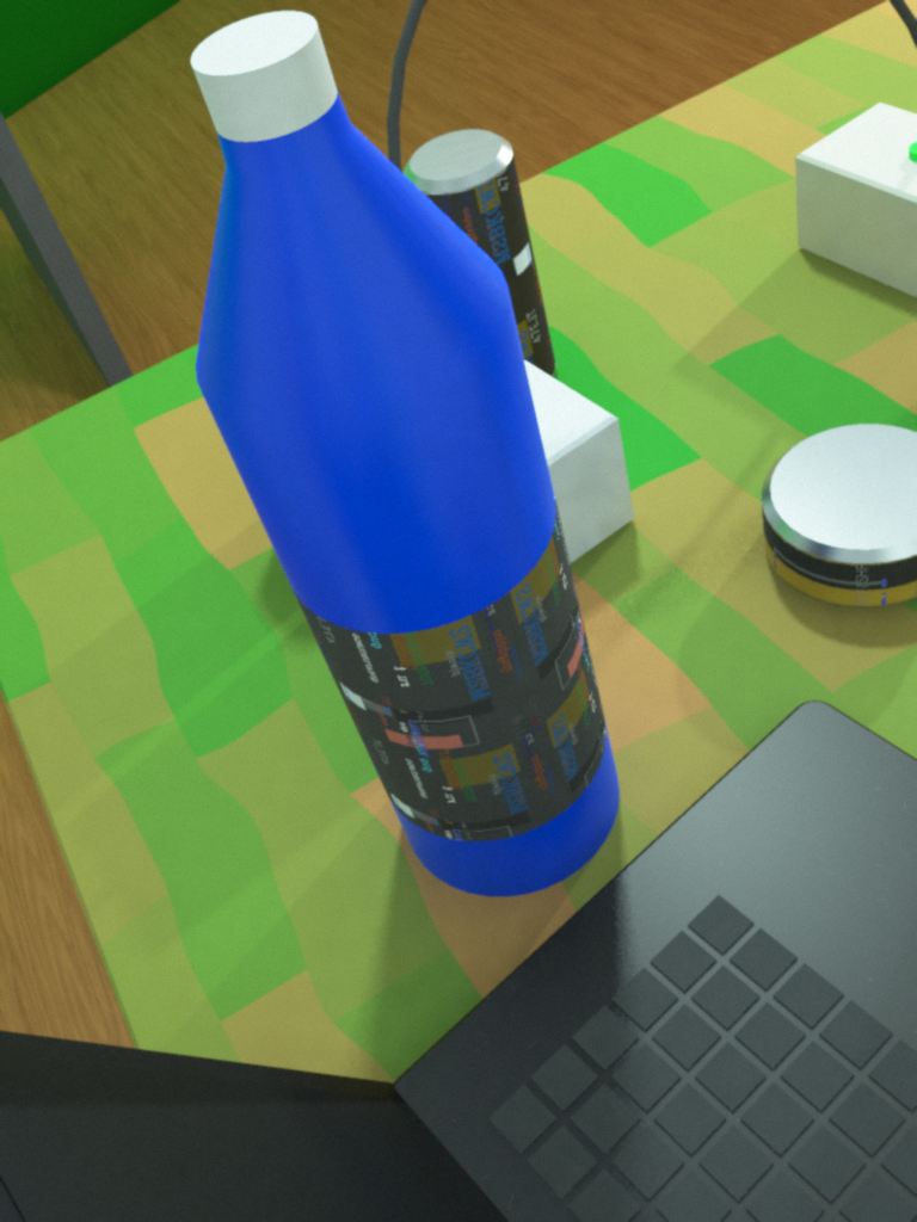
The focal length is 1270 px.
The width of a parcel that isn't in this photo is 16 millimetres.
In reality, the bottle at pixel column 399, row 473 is 84 millimetres wide.
